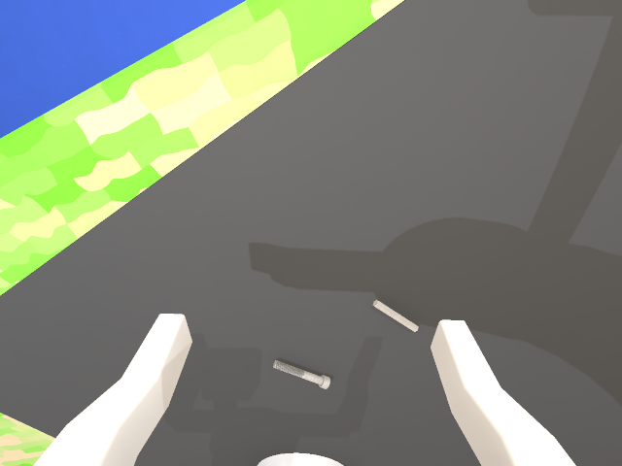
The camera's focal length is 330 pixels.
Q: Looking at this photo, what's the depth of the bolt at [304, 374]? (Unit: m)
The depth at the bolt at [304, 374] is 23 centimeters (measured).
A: 0.23
